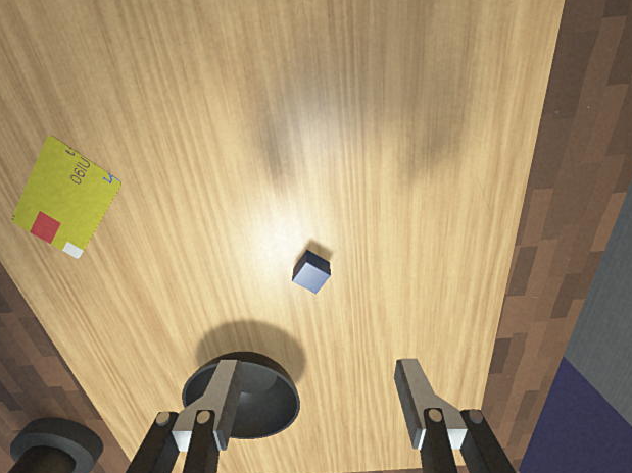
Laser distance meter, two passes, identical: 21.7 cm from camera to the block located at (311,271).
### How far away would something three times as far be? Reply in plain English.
That would be 65.1 cm.

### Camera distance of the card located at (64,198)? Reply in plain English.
The depth is 21.3 cm.

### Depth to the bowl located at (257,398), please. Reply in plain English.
29.8 cm.

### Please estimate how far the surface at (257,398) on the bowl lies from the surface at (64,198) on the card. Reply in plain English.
It comes to 24.5 cm.

